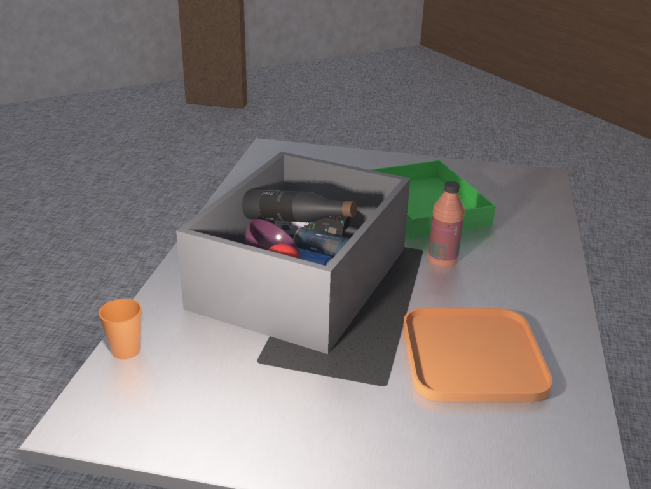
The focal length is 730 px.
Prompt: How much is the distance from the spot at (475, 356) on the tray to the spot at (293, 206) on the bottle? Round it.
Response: 0.4 m.

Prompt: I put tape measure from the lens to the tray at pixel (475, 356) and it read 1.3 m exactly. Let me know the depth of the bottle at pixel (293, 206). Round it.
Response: 1.4 m.

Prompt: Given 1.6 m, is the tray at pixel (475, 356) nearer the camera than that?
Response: Yep.

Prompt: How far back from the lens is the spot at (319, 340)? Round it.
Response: 1.3 m.

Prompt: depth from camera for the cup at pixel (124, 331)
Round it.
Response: 1.2 m.

